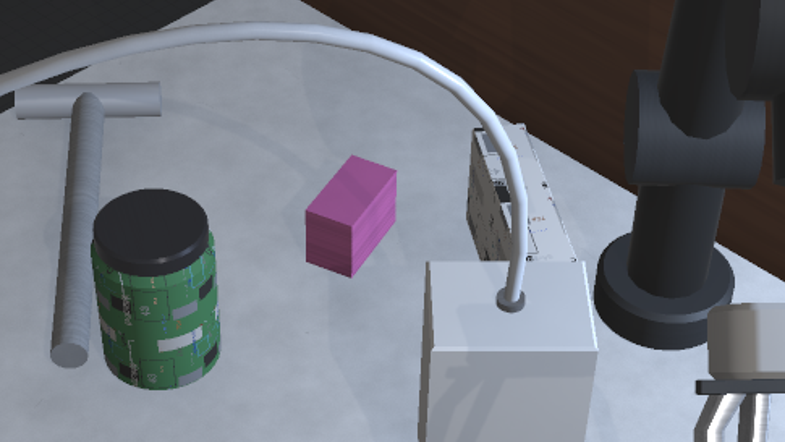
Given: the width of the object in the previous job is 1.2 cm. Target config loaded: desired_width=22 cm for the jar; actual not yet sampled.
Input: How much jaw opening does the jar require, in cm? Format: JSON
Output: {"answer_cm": 8}
